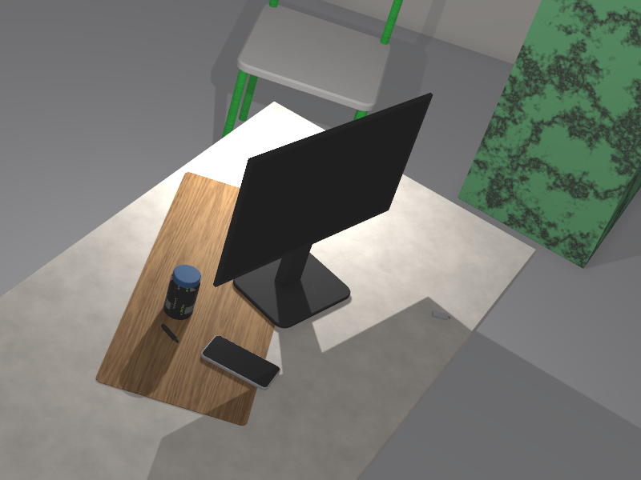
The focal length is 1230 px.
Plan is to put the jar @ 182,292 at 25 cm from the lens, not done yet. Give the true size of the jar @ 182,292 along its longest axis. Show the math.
Distance ≈ 242.6 cm
Edge pixels: (175, 318), (189, 265)
Span in the image = √((189 − 175)² + (318 − 265)²) = 55 px
Real span = distance × span in the image ÷ focal length = 242.6 × 55 ÷ 1230 = 10.8 cm
